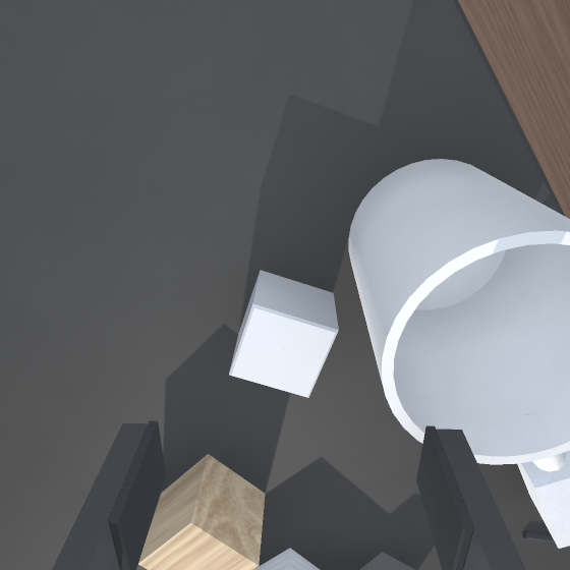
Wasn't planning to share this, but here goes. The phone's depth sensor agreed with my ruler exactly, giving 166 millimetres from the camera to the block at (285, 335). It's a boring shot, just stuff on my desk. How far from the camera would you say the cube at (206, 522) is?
about 205 millimetres
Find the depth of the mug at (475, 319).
about 175 millimetres
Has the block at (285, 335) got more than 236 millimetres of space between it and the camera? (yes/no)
no
